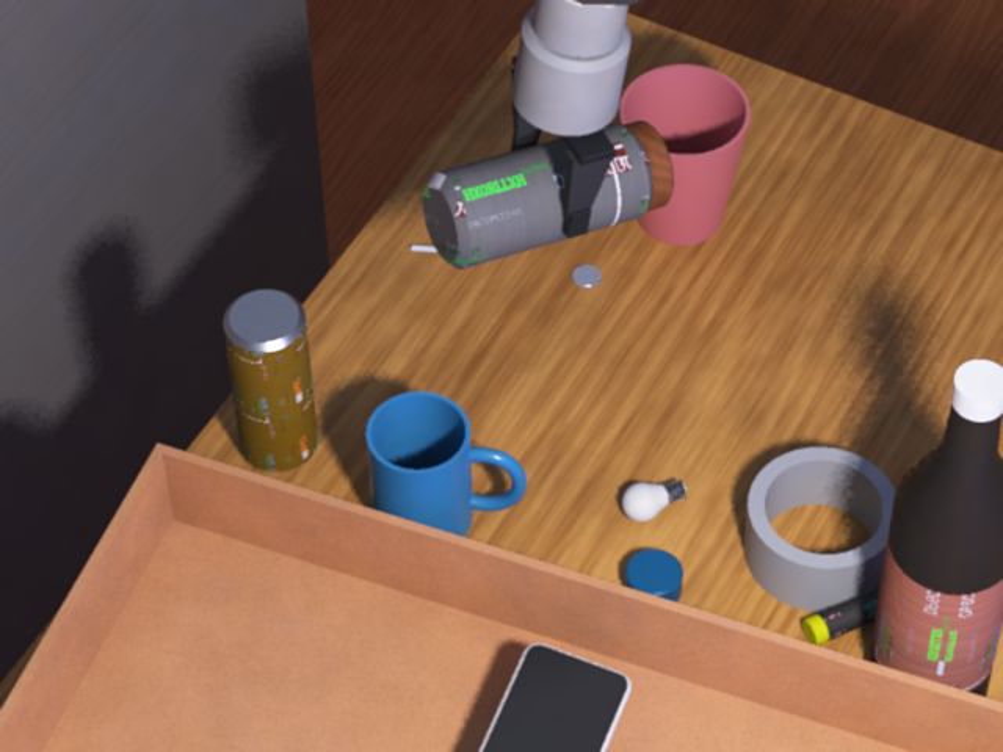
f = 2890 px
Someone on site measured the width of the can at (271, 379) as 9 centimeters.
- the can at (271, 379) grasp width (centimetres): 9
